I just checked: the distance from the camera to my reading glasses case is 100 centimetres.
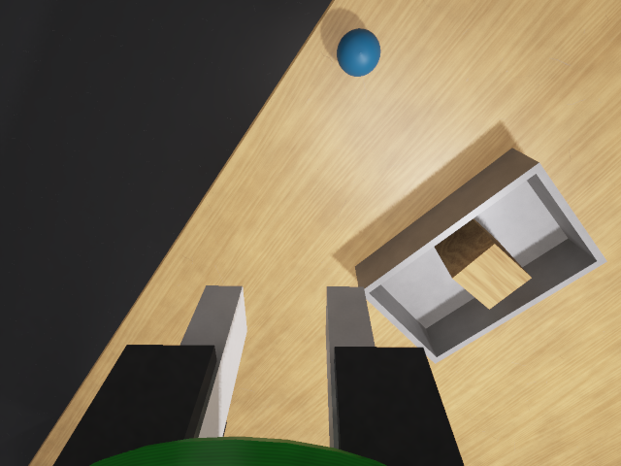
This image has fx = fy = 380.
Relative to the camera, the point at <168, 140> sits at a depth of 108 centimetres.
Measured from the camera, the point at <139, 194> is 116 centimetres away.
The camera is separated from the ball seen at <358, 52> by 32 centimetres.
